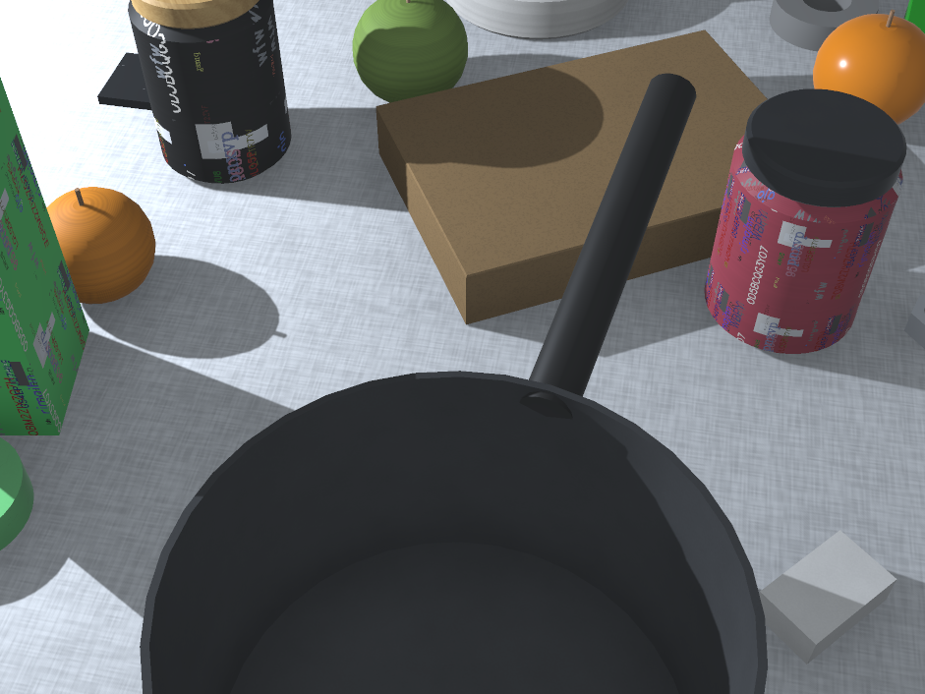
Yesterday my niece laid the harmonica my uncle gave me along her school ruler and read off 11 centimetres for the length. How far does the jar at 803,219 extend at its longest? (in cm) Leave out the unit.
12.9
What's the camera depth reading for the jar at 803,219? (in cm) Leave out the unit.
52.9
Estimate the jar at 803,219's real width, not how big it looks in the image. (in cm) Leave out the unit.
7.4
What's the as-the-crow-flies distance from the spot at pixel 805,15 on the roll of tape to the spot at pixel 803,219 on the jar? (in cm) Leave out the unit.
29.7
